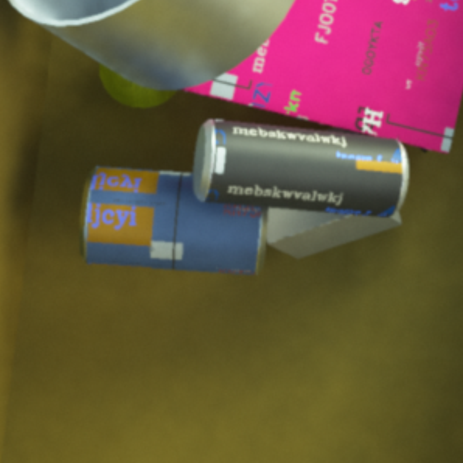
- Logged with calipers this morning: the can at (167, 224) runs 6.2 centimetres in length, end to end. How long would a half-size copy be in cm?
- That comes to 3.1 centimetres.
